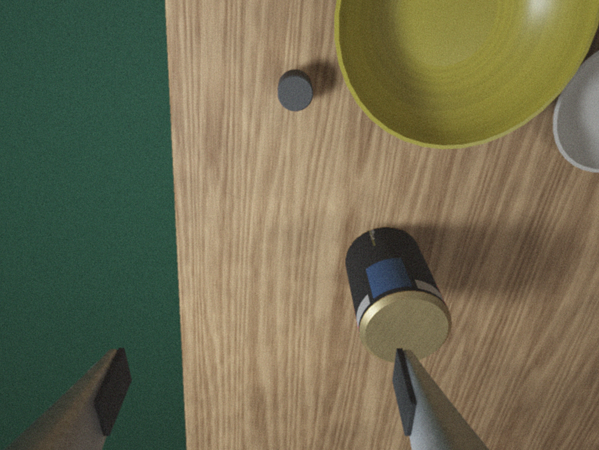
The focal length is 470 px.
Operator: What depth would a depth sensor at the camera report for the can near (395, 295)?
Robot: 361 millimeters
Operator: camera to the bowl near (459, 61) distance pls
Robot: 379 millimeters
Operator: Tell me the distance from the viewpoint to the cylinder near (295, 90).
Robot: 365 millimeters
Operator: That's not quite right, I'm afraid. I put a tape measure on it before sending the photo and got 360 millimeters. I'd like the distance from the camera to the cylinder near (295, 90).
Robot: 360 millimeters
